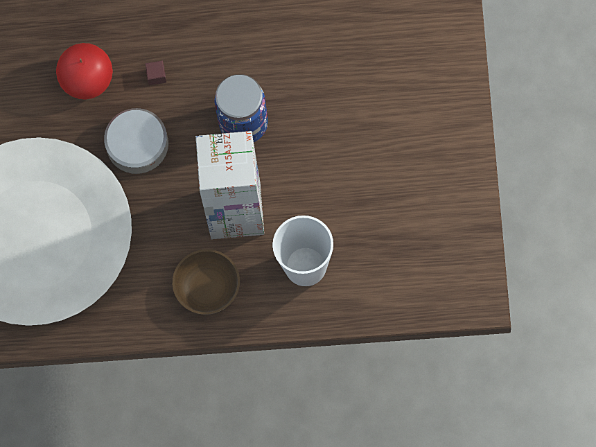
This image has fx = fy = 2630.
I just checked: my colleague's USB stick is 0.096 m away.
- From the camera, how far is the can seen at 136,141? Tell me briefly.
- Somewhere near 3.55 m.
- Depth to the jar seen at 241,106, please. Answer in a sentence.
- That's 3.48 m.
